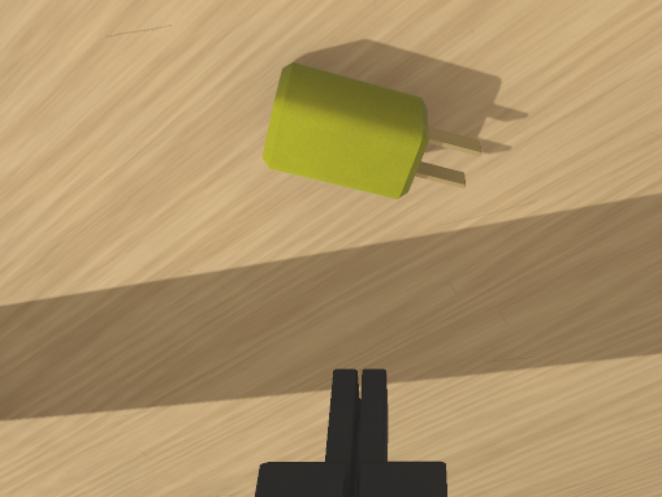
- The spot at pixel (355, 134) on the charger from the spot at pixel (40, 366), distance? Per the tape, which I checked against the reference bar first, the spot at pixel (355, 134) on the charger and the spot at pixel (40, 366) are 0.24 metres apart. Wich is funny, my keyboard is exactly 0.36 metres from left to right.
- I get 0.24 metres.
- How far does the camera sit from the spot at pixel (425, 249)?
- The depth is 0.3 metres.
